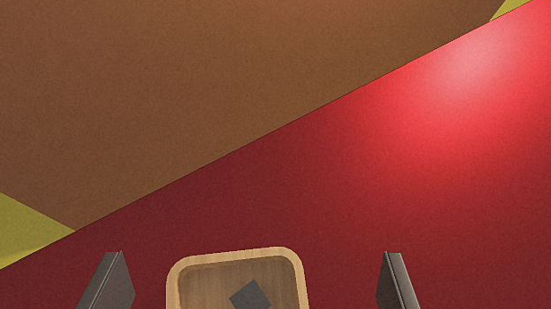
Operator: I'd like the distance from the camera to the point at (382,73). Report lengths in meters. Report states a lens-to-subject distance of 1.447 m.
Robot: 1.447
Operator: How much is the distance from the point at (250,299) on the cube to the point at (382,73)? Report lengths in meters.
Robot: 1.284
